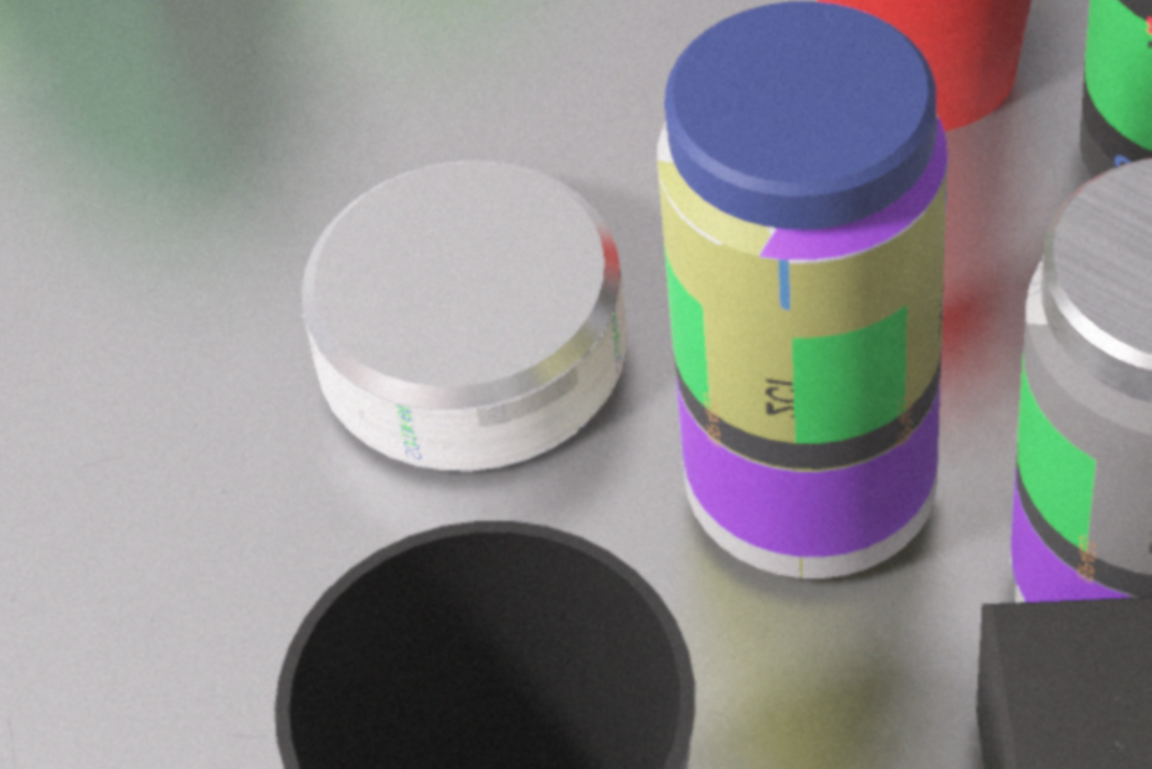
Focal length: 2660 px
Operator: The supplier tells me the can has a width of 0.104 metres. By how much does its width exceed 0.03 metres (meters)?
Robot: That comes to 0.074 metres.
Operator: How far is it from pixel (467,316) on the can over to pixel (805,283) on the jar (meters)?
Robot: 0.172 metres
